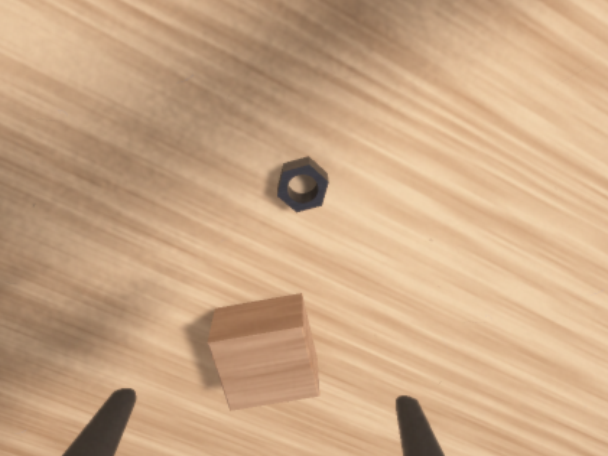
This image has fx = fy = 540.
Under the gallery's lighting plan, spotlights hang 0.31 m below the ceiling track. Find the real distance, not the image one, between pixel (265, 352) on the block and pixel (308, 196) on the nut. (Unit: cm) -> 7.1 cm
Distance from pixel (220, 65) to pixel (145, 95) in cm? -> 3.3 cm
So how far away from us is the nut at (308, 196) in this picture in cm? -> 22.8 cm
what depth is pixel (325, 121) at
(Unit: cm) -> 21.8 cm
